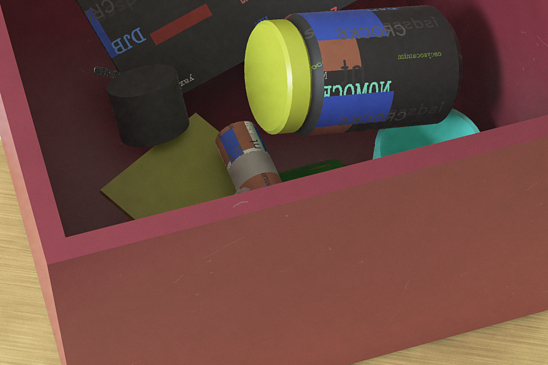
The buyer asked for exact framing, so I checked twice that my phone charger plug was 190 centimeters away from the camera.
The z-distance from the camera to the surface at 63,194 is 108 centimeters.
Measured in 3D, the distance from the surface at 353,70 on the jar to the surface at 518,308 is 19 centimeters.
